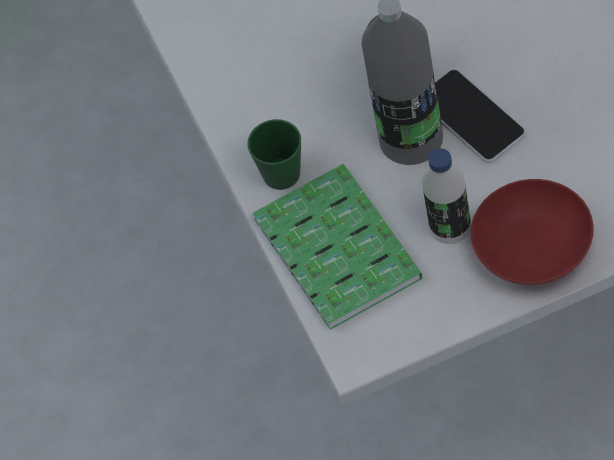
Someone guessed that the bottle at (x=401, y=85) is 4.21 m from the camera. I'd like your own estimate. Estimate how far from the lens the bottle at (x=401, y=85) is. 4.87 m, roughly.
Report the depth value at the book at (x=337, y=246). Around 4.96 m.
